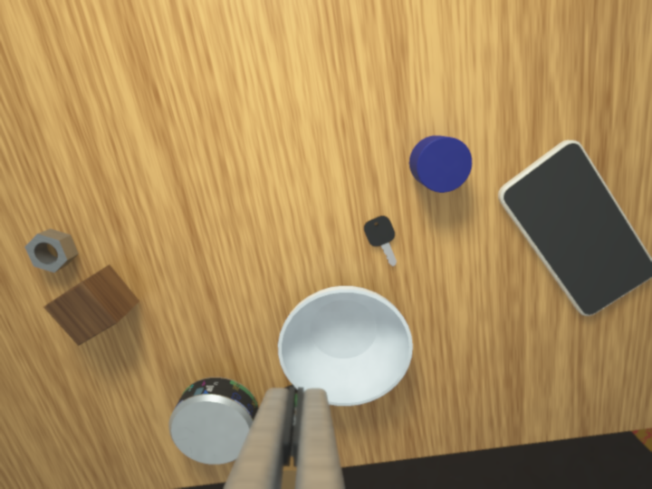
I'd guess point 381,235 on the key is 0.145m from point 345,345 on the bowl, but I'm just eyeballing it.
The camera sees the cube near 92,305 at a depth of 0.328m.
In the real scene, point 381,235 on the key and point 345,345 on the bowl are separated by 0.117m, point to point.
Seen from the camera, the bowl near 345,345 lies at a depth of 0.385m.
